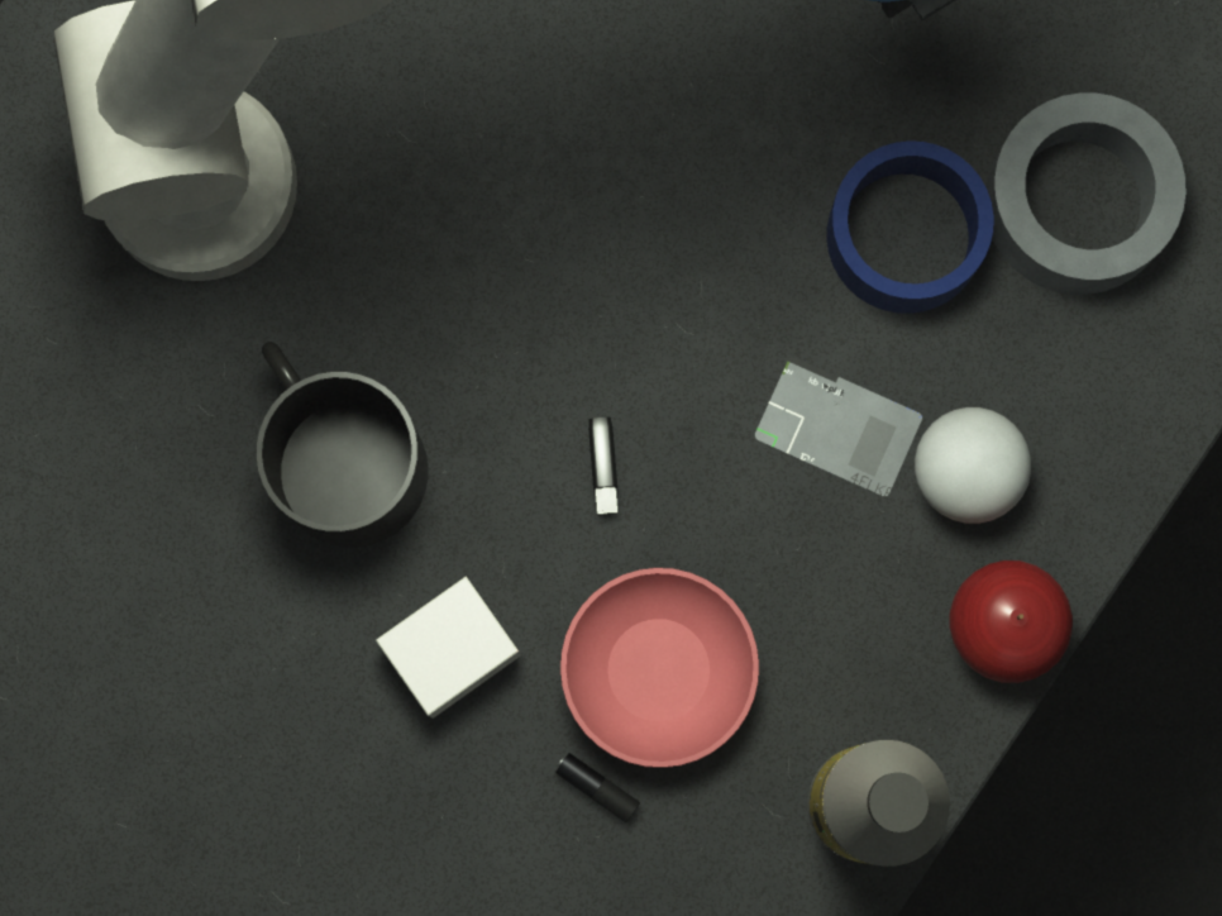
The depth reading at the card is 1.7 meters.
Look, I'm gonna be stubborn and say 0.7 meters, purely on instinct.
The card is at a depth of 1.7 meters.
